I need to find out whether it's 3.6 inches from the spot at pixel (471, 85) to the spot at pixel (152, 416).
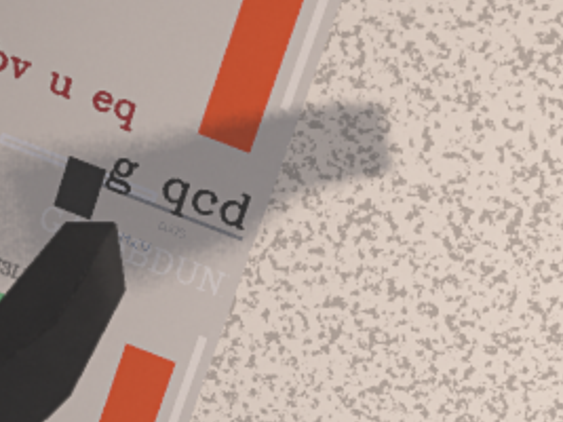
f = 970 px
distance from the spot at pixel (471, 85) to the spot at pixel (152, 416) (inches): 4.8
